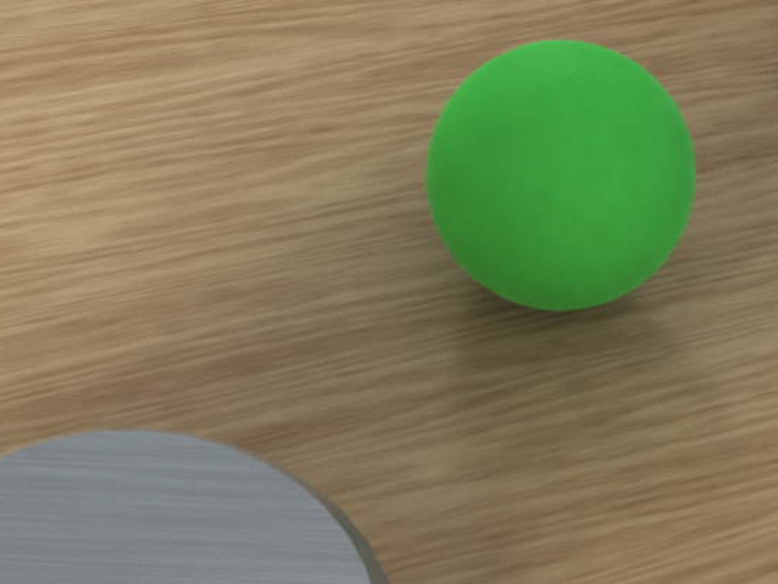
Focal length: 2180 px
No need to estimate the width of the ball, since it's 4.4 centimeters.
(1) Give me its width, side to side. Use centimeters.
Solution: 4.4 centimeters.
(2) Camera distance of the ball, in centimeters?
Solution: ~34.4 centimeters.
